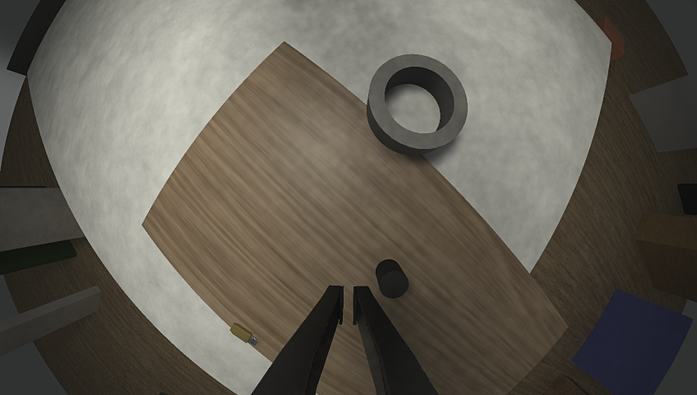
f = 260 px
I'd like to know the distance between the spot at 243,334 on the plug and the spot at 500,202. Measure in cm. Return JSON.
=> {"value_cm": 38.6}
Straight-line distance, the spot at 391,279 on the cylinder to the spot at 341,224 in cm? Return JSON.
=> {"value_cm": 8.8}
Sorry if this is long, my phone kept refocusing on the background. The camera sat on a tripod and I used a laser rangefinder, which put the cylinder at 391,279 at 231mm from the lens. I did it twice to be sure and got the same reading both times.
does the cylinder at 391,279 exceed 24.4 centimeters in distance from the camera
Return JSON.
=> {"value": false}
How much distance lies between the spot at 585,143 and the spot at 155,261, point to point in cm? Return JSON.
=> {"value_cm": 66.6}
